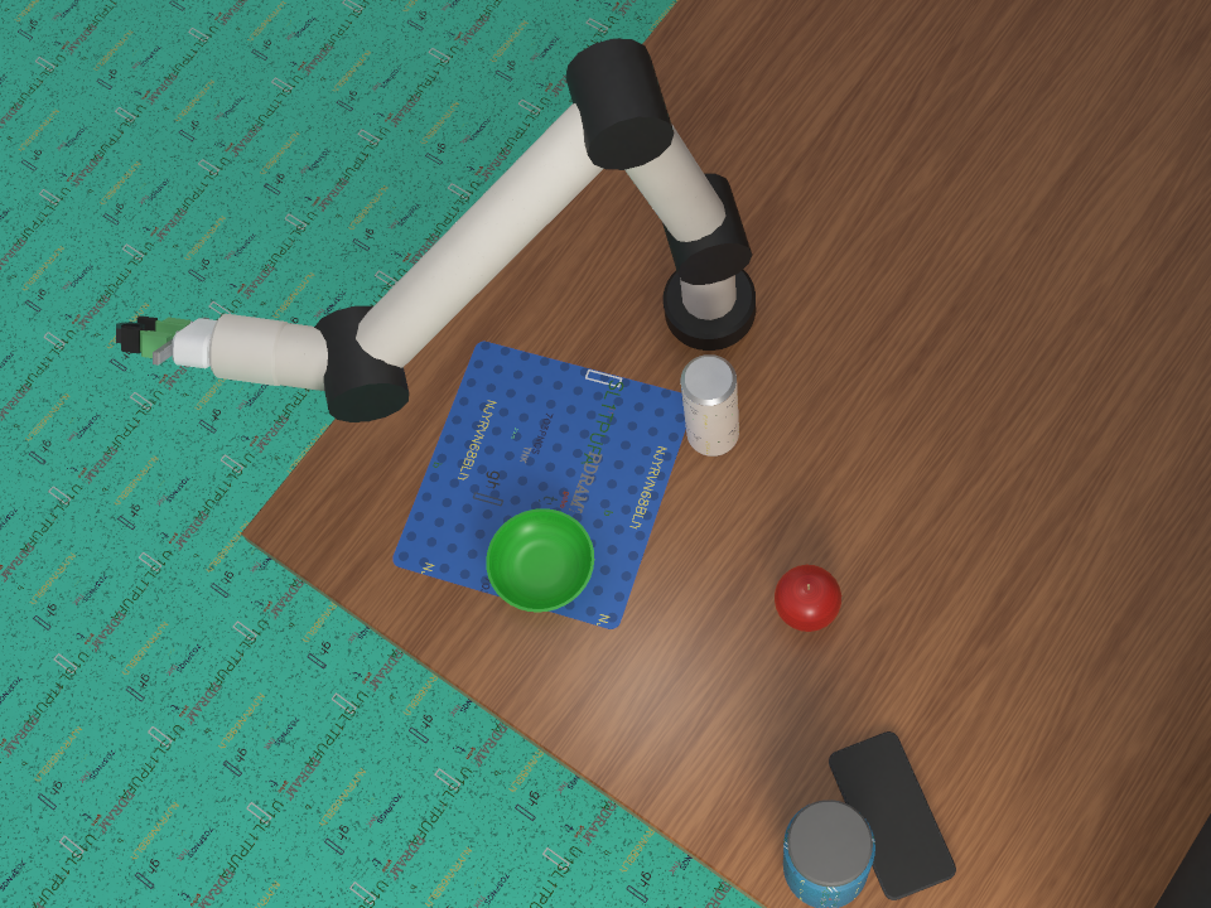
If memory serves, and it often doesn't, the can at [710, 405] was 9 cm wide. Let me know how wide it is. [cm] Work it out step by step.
Distance ≈ 160.4 cm
Edges: (683, 406), (737, 404)
Apparent size = √((737 − 683)² + (406 − 404)²) = 54 px
Focal length ≈ 1690 px
Actual size = distance × apparent size / focal length = 160.4 × 54 / 1690 = 5.1 cm
